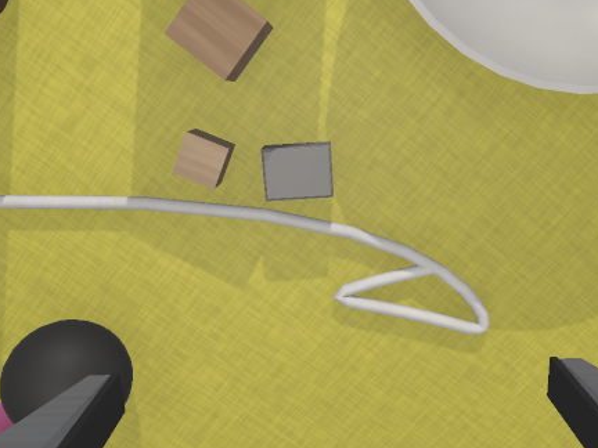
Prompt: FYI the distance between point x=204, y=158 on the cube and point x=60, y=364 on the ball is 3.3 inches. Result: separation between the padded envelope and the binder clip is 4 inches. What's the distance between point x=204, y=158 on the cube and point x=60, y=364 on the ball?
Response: The straight-line distance between point x=204, y=158 on the cube and point x=60, y=364 on the ball is 3.3 inches.

